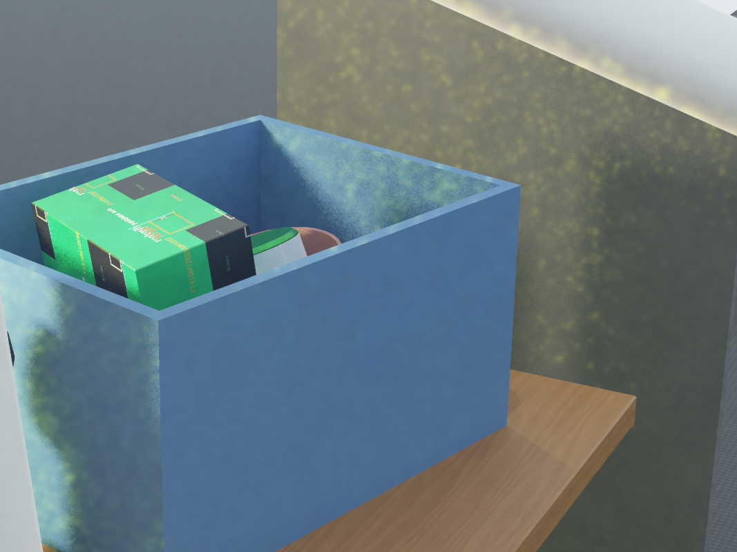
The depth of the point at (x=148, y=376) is 1.084 metres.
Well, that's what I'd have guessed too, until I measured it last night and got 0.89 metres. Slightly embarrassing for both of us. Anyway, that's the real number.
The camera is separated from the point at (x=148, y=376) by 0.89 metres.
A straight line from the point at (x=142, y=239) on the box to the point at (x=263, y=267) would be 0.13 metres long.
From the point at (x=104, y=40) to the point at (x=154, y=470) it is 3.864 metres.
